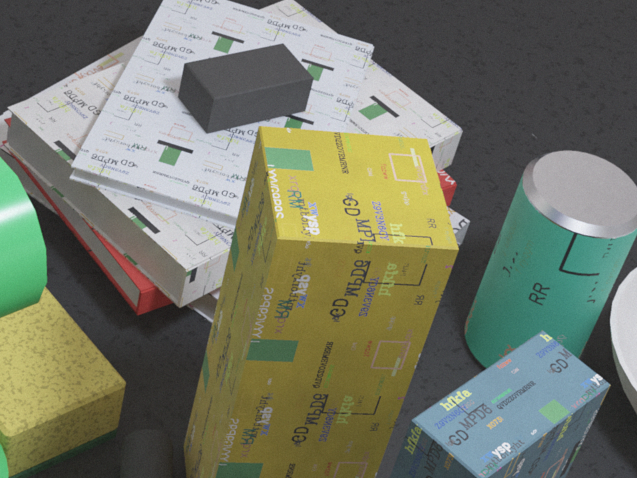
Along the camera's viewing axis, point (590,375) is 63.4 centimetres out.
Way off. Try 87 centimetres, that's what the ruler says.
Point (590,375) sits 87 centimetres from the camera.
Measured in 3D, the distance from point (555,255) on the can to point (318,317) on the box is 28.3 centimetres.
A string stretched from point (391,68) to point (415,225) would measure 62.4 centimetres.
